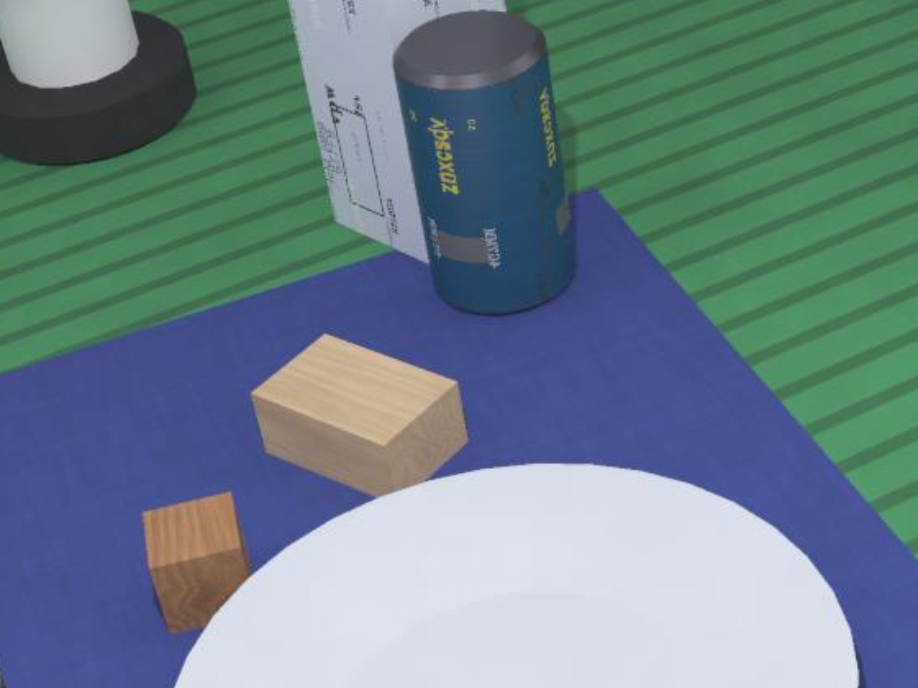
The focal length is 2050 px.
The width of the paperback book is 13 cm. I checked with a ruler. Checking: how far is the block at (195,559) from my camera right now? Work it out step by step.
Actual size: about 3.6 cm
Edge pixels: (150, 574), (246, 552)
Size in pixels = sqrt((246 - 150)^2 + (574 - 552)^2) = 98 px
Depth = focal length * actual size / size in pixels = 2050 * 3.6 / 98 = 75.3 cm
